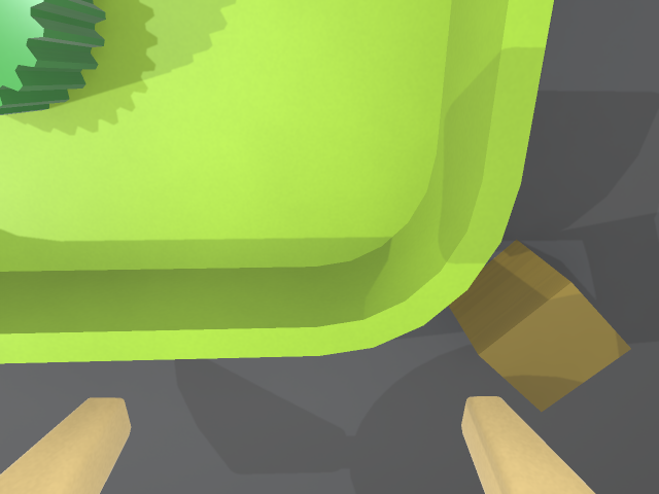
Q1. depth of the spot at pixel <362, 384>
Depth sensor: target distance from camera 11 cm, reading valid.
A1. 11 cm

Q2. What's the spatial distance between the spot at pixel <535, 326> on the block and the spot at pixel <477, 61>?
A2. 5 cm

